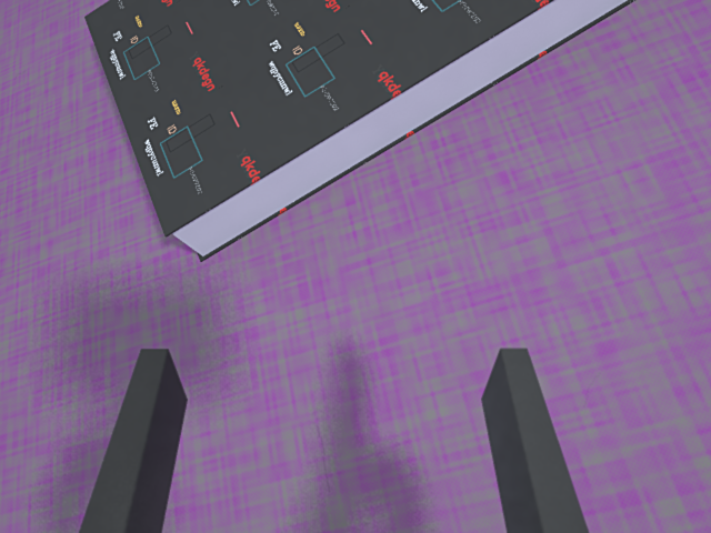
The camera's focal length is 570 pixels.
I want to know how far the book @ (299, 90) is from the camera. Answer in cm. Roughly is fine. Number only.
23
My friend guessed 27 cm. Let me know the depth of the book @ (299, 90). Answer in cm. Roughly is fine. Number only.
23
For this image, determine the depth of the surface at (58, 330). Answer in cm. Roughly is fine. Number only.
26
